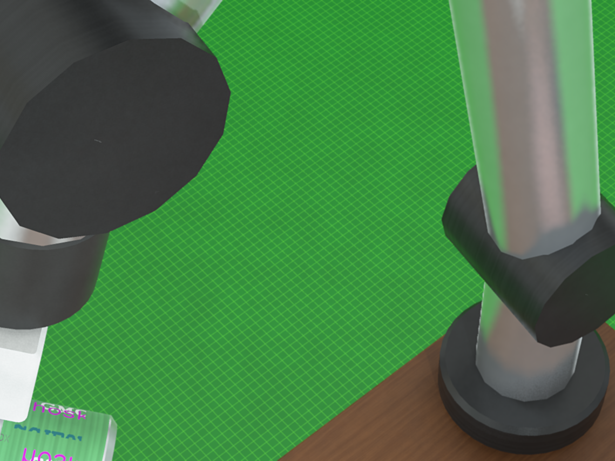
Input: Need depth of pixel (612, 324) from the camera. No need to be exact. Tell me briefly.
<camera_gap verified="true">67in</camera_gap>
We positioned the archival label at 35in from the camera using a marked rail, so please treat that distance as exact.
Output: Depth: 67in.
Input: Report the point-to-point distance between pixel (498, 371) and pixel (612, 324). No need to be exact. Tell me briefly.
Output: 34in
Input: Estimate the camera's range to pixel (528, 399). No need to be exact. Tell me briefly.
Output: Depth: 34in.
